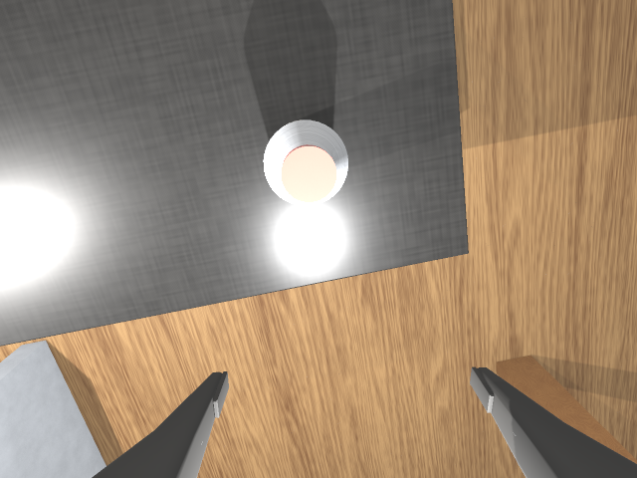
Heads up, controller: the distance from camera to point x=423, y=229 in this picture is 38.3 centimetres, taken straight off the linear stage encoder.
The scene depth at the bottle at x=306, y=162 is 19.7 centimetres.
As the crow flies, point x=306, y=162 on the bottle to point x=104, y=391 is 129.7 centimetres.
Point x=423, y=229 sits 38.3 centimetres from the camera.
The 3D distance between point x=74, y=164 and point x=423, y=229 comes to 34.1 centimetres.
